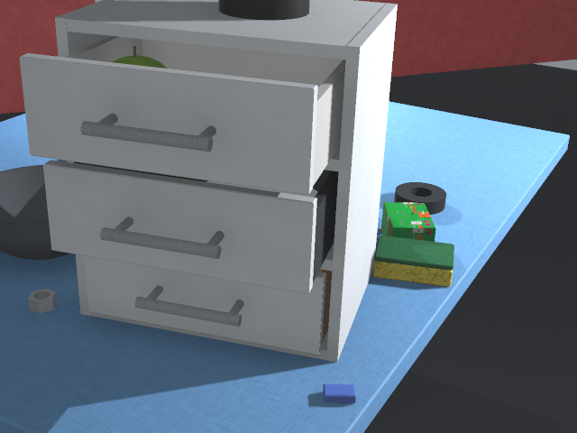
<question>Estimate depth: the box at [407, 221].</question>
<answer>1002 mm</answer>
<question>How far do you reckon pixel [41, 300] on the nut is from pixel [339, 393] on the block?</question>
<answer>336 mm</answer>
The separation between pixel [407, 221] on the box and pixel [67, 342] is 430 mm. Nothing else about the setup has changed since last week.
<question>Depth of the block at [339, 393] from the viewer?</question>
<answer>734 mm</answer>
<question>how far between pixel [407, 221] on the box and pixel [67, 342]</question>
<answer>430 mm</answer>
